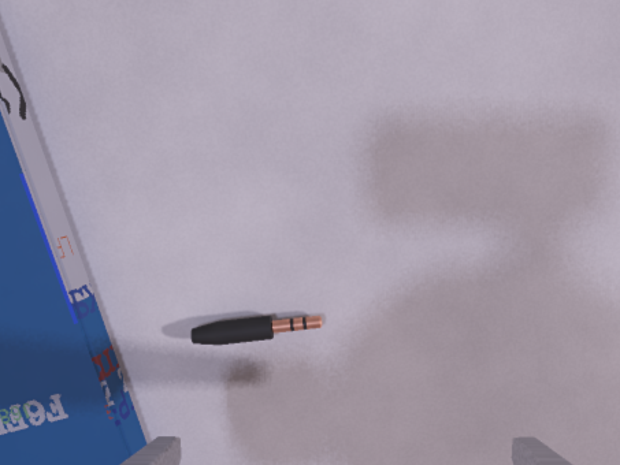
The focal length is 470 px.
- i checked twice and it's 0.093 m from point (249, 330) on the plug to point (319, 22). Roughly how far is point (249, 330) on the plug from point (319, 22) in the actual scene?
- 0.093 m
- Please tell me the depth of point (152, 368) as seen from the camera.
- It's 0.152 m away.
